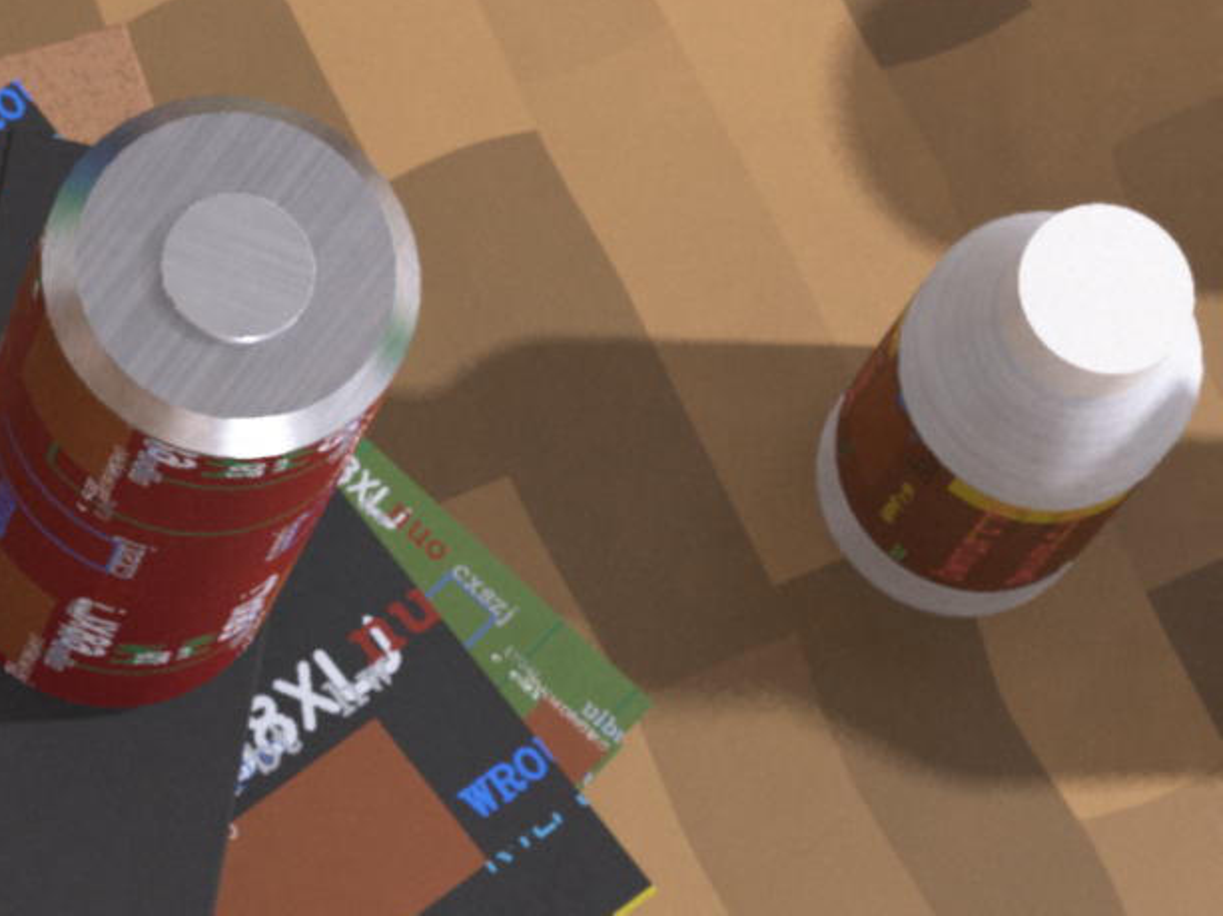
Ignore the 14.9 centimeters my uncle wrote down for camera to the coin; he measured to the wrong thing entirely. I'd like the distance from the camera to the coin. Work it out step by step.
Actual size ≈ 2.1 cm
Opposite edges: (167, 238), (306, 298)
Apparent size = √((306 − 167)² + (298 − 238)²) = 151 px
Focal length ≈ 7710 px
Distance from the camera = focal length × actual size ÷ apparent size = 7710 × 2.1 ÷ 151 = 107.2 cm
